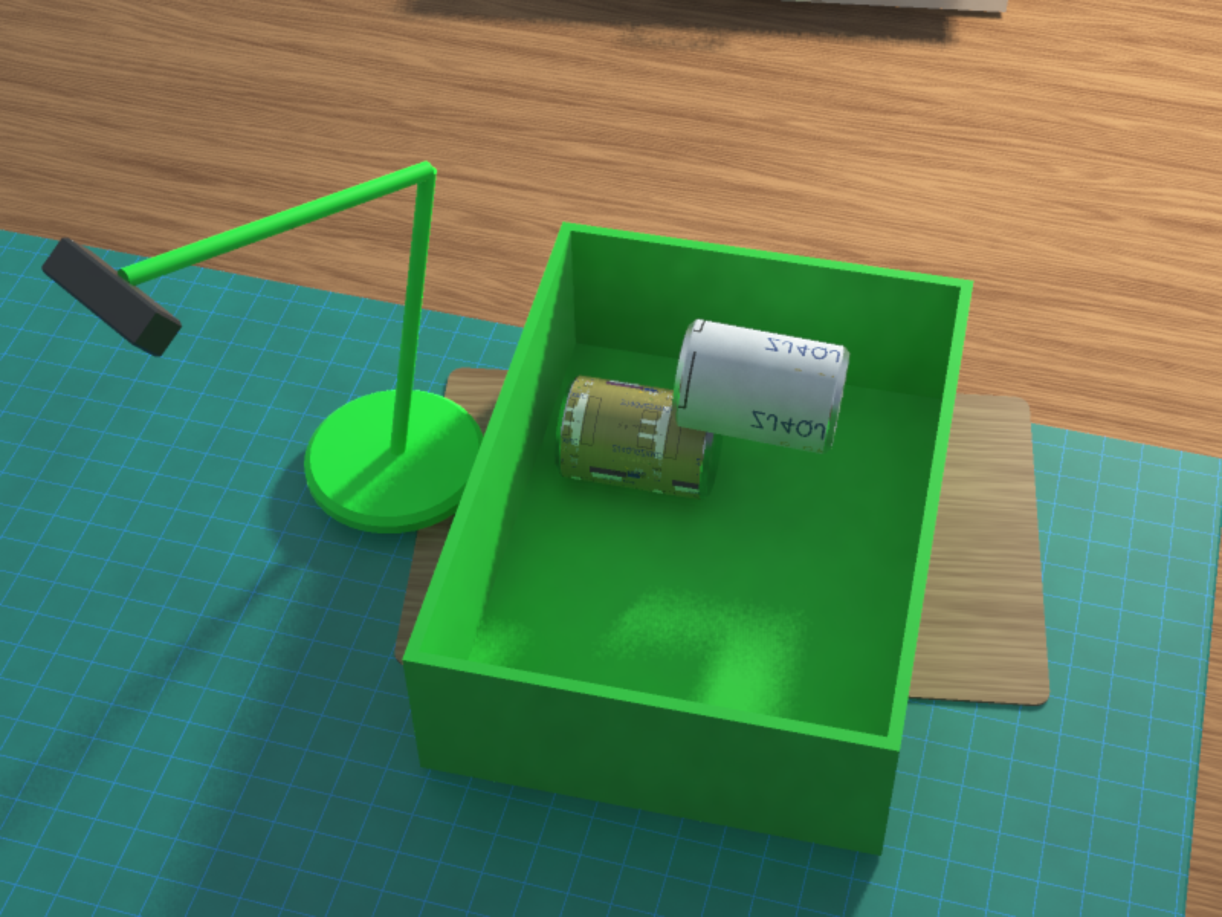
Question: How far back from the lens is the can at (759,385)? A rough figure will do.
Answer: 1.3 m.

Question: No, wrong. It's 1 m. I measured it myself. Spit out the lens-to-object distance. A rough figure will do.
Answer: 1 m.

